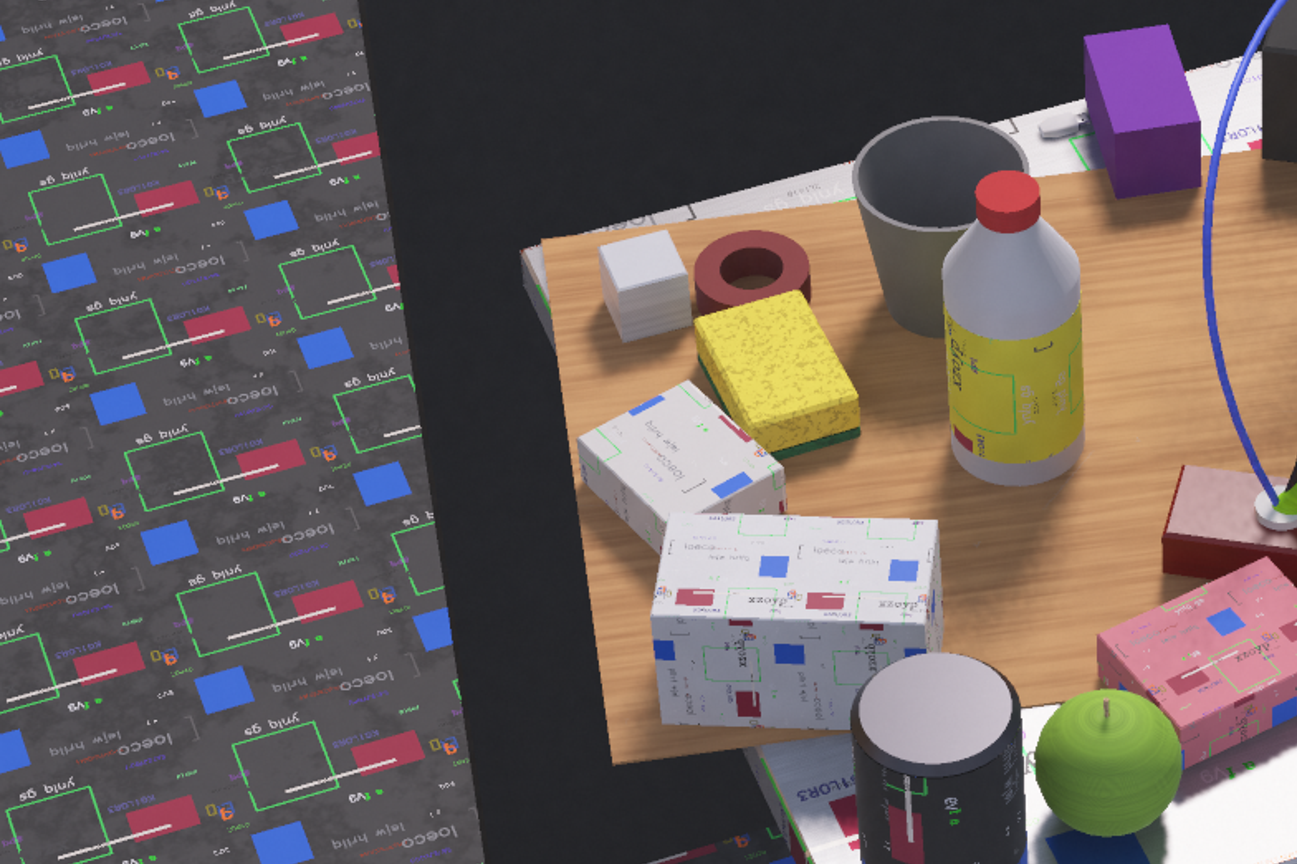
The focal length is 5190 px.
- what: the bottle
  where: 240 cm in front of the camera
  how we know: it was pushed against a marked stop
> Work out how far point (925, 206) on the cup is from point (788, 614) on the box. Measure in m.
0.33
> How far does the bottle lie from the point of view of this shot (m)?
2.4
